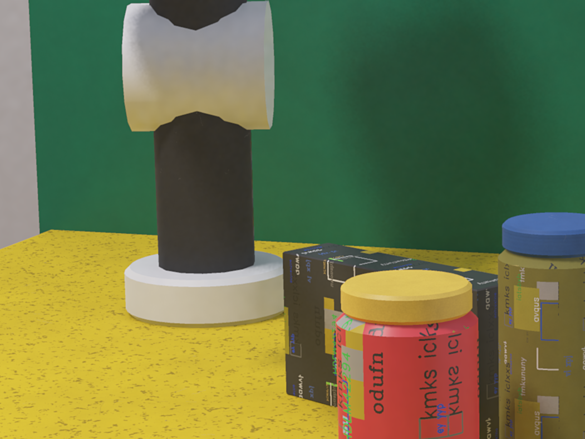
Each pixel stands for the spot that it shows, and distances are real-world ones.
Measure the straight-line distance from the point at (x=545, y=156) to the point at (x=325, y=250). 45.2cm
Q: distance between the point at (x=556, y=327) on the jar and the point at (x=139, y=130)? 50cm
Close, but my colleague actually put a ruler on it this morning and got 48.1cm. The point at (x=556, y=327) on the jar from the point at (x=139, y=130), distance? 48.1cm
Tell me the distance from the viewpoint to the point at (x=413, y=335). 104cm
